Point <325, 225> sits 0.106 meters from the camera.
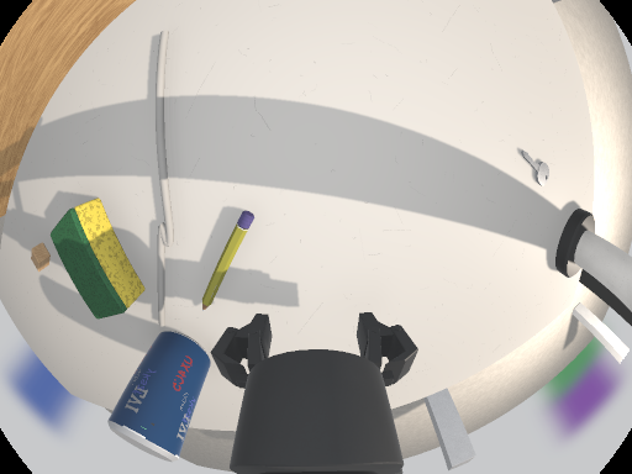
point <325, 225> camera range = 0.106 meters.
